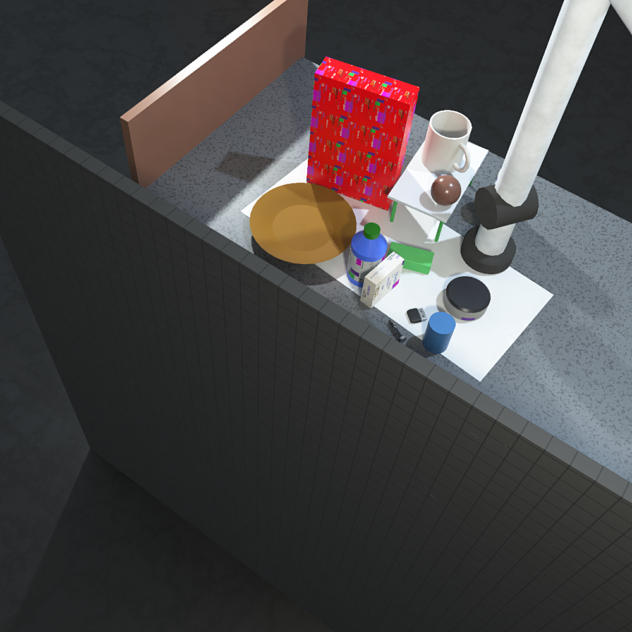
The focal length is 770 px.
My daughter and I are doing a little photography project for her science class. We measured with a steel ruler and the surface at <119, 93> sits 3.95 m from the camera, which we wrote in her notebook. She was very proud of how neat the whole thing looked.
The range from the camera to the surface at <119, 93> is 3.95 m.
